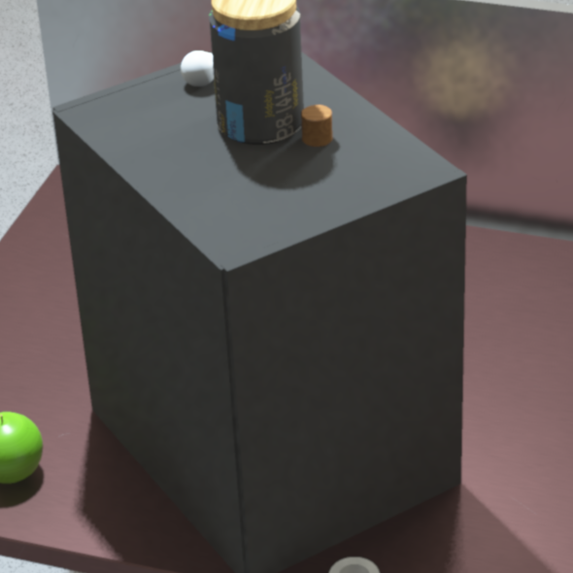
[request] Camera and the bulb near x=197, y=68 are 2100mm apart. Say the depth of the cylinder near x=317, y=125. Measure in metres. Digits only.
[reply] 2
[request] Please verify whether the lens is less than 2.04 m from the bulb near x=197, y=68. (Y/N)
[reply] N
